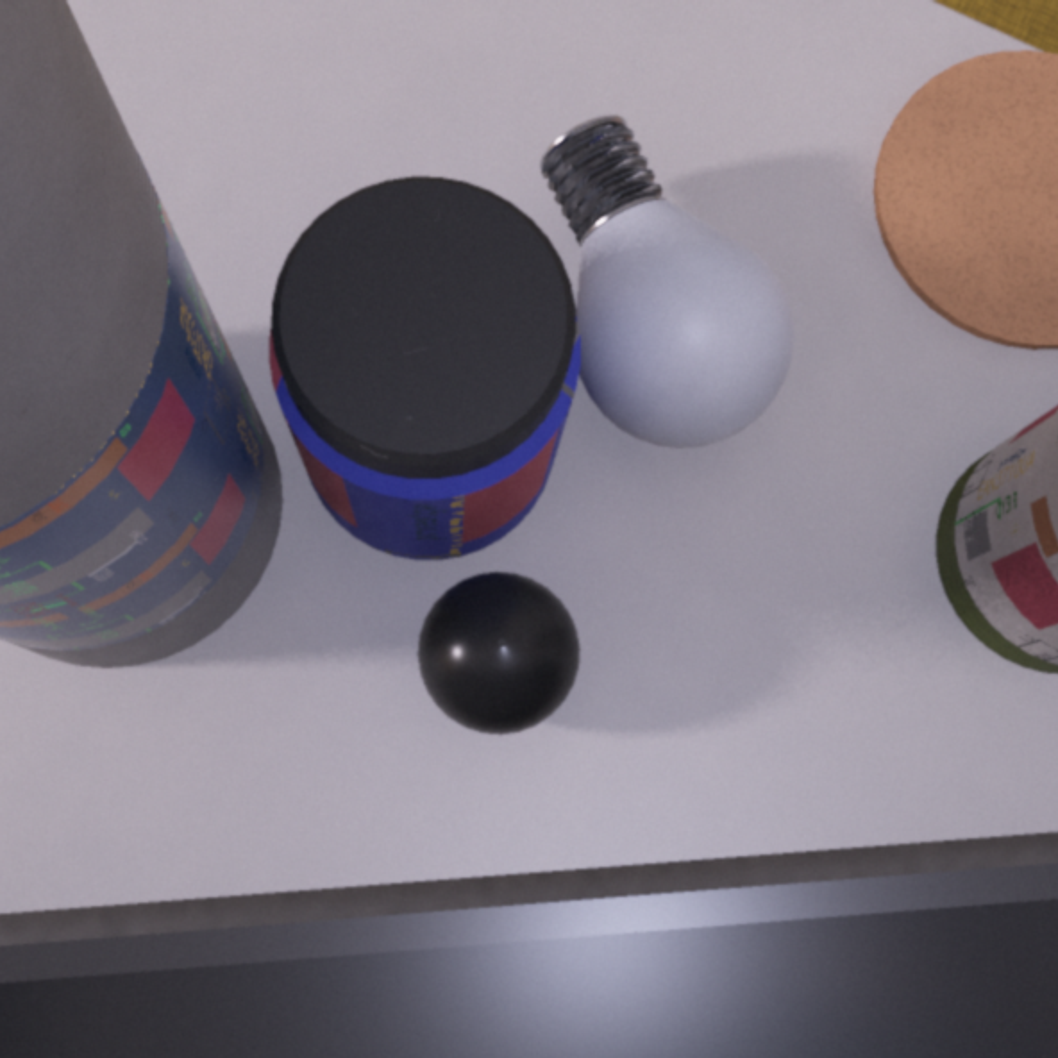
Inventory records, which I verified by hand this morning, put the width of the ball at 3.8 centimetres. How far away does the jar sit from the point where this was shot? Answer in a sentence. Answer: The depth is 27.5 centimetres.
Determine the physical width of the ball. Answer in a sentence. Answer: You said it's 3.8 centimetres.
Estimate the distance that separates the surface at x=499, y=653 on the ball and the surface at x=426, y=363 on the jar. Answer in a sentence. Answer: I get 7.8 centimetres.
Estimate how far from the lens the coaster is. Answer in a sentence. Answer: That's 38.5 centimetres.
